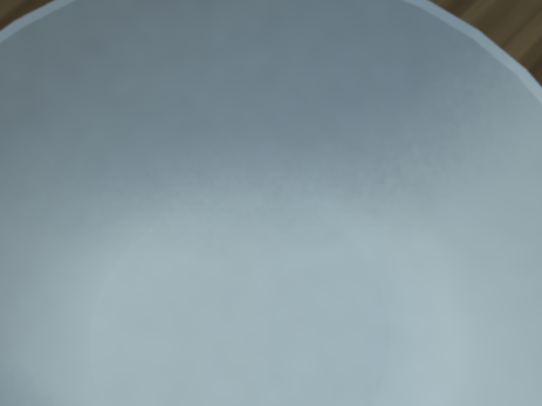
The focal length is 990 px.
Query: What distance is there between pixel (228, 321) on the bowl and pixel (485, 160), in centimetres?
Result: 8 cm
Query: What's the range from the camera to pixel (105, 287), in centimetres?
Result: 26.9 cm
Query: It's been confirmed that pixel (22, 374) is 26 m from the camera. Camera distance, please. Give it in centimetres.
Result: That 26 m doesn't fit this picture. I'd estimate 25.5 cm.
